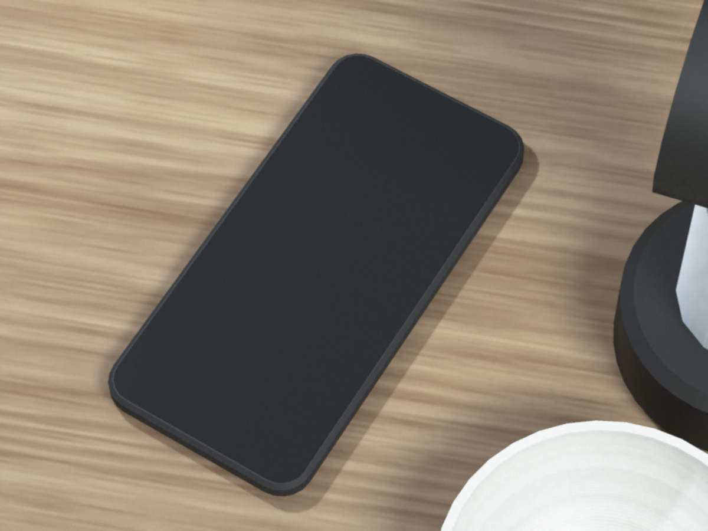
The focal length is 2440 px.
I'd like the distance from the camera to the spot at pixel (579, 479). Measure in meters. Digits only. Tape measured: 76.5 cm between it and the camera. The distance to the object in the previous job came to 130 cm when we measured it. 0.765
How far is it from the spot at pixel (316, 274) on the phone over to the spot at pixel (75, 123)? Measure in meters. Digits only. 0.106
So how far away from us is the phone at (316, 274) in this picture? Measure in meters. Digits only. 0.808
